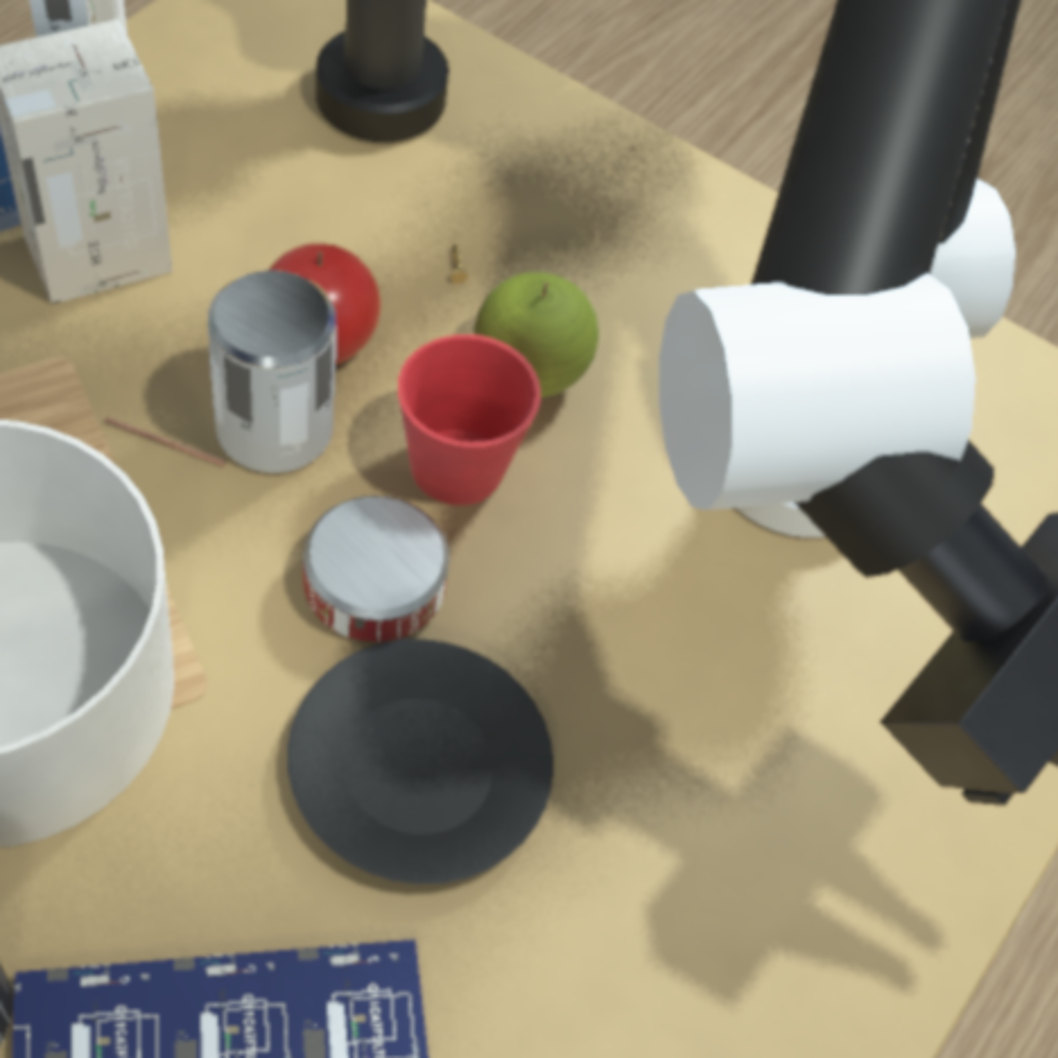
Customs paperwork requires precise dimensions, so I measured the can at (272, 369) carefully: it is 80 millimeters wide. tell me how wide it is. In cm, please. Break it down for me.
True size ≈ 8.0 cm (your figure)
Answer: 8.0 cm
